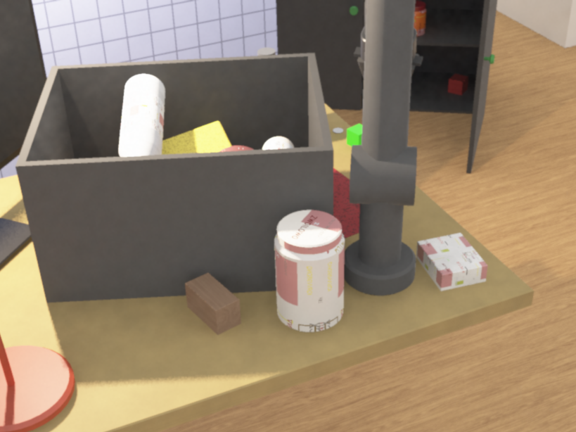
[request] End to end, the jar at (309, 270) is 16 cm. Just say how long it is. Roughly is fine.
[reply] 16 cm
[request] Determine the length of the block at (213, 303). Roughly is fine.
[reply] 9 cm
